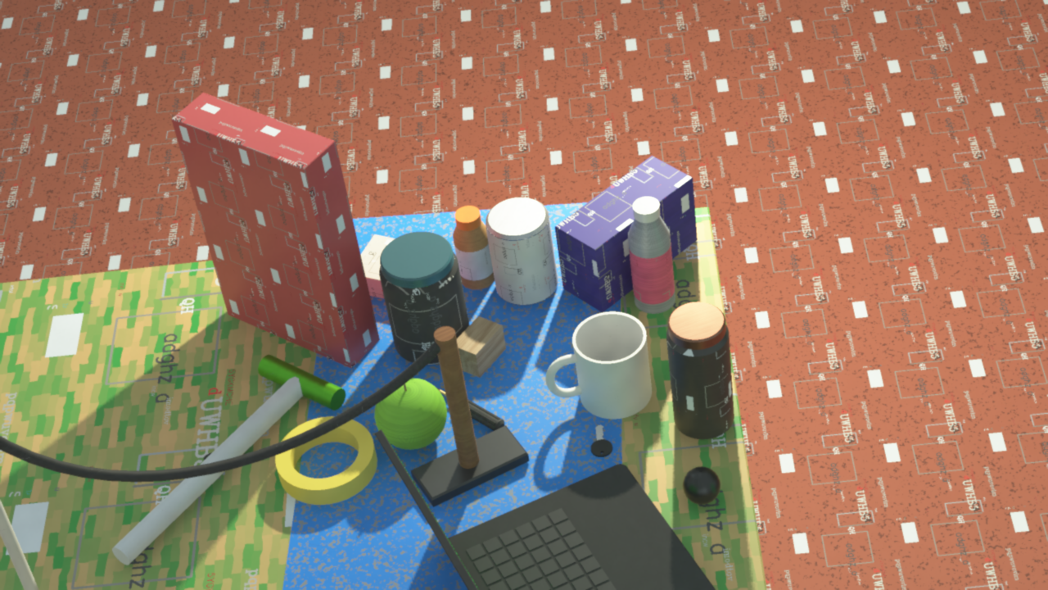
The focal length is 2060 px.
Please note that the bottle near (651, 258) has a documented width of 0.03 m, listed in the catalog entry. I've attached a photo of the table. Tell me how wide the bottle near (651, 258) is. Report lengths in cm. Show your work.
True size = 3.0 cm (as stated)
Answer: 3.0 cm
